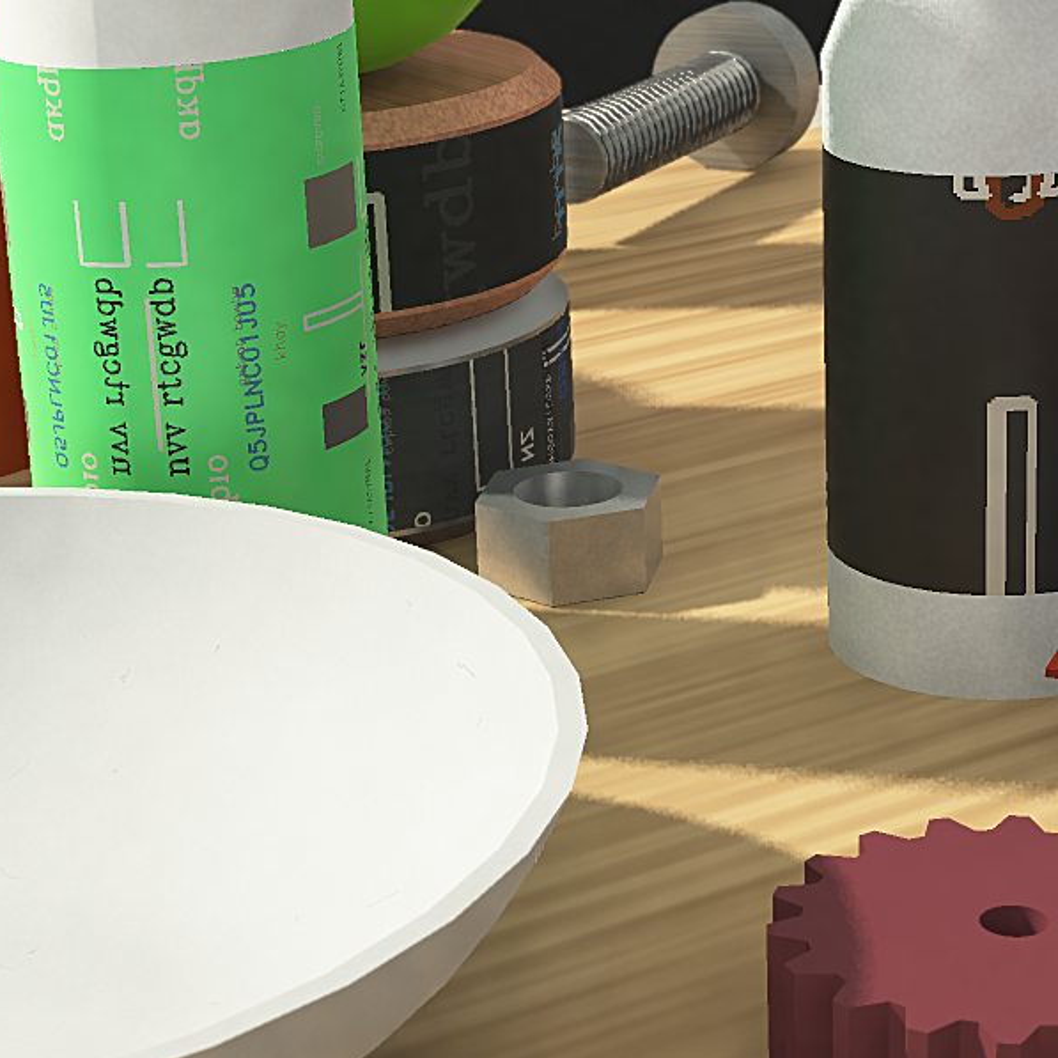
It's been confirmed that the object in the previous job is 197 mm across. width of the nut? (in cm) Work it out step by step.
Depth ≈ 44.5 cm
Edge pixels: (478, 536), (662, 530)
Size in the image = √((662 − 478)² + (536 − 530)²) = 184 px
Focal length ≈ 2960 px
Real size = depth × size in the image / focal length = 44.5 × 184 / 2960 = 2.8 cm
